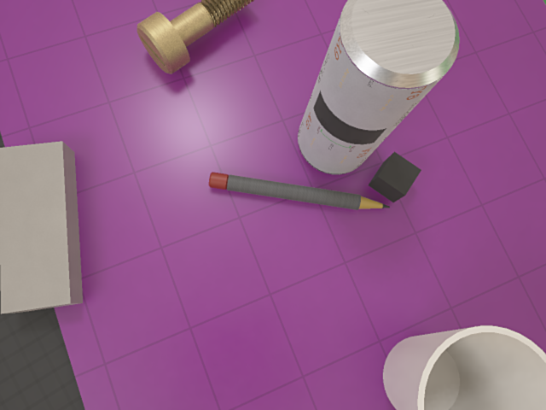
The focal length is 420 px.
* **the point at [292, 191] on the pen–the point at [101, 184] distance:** 130 millimeters
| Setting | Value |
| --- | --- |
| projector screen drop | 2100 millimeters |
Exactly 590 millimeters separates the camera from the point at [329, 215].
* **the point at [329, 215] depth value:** 590 millimeters
